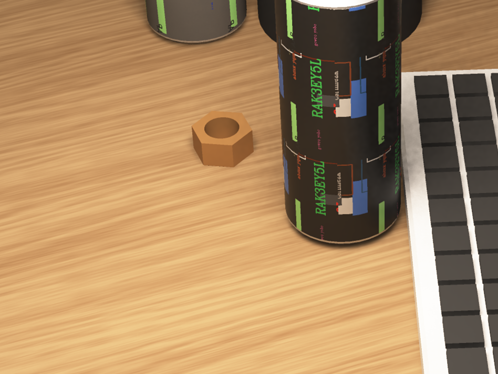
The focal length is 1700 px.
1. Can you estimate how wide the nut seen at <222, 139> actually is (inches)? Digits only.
1.1
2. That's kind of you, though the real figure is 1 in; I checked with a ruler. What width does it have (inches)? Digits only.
1
